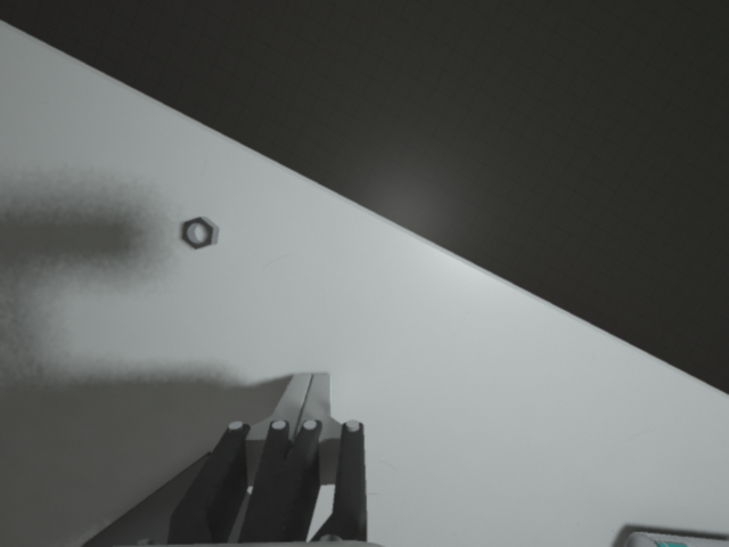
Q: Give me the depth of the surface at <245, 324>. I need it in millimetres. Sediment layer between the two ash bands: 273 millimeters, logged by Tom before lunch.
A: 155 millimeters
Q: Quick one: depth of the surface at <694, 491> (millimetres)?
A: 178 millimeters
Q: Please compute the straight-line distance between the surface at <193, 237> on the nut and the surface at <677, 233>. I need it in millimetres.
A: 1190 millimeters
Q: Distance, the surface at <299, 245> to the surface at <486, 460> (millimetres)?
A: 149 millimeters
